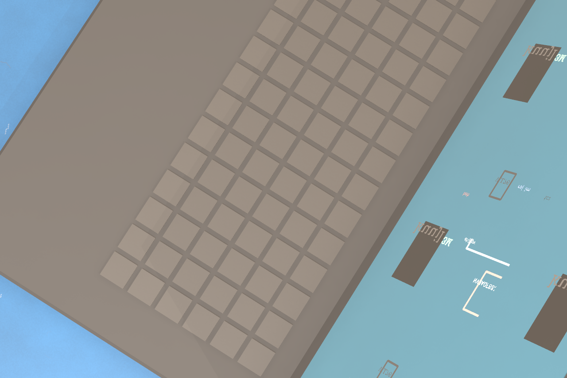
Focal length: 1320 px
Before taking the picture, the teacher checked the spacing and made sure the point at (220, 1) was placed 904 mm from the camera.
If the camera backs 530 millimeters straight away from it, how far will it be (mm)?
1434 millimeters.
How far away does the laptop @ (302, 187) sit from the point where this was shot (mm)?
~889 millimeters.
